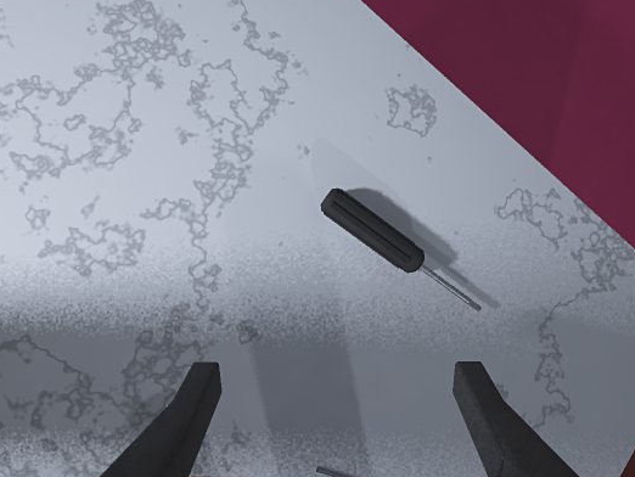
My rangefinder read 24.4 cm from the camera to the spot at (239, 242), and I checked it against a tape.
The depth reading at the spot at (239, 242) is 24.4 cm.
